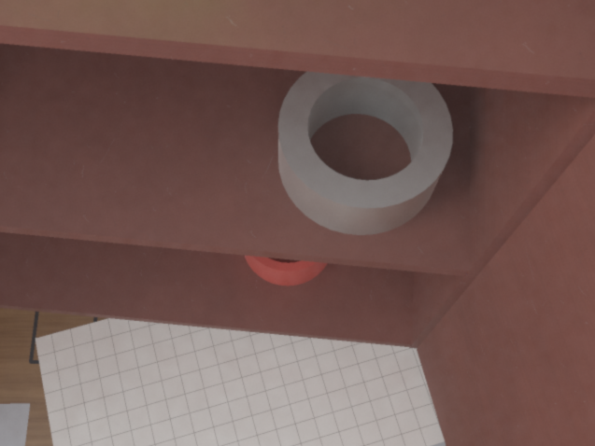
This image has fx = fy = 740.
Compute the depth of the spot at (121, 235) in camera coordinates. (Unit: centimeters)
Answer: 50.3 cm.
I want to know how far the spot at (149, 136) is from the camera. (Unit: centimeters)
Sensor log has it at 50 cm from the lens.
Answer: 50 cm.
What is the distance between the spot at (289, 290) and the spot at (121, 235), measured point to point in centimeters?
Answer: 24.9 cm.
